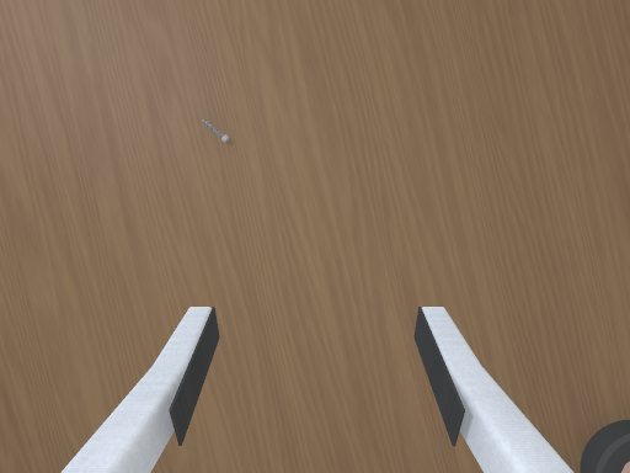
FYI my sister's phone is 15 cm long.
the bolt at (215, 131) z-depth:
31 cm
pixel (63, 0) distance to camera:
32 cm
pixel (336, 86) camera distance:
32 cm
